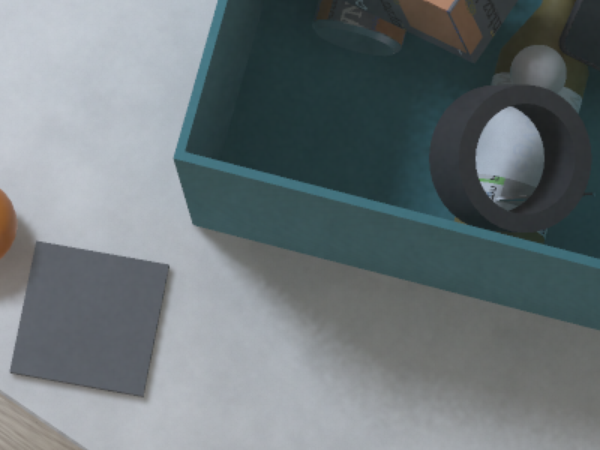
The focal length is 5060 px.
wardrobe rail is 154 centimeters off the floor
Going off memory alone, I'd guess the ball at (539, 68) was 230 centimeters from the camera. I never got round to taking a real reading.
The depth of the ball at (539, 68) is 353 centimeters.
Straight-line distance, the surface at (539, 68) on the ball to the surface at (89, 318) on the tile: 37 centimeters.
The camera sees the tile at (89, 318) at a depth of 361 centimeters.
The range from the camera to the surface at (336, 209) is 343 centimeters.
